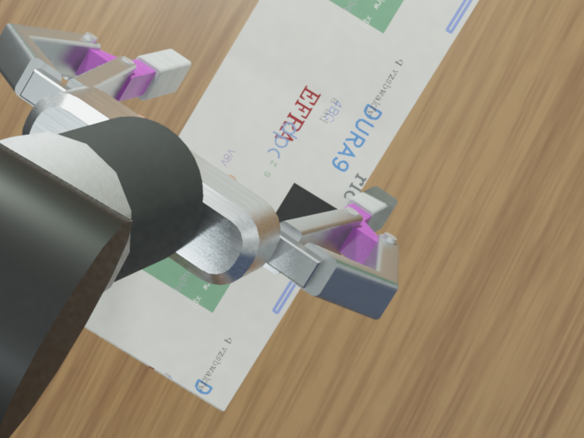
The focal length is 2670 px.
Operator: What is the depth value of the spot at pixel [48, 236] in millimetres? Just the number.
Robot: 628
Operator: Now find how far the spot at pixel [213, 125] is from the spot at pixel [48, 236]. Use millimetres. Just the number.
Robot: 282
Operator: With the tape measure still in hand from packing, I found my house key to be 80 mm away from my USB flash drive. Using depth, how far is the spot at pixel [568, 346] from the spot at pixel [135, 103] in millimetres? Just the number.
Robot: 228
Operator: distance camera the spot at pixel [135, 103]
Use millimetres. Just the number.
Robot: 1233
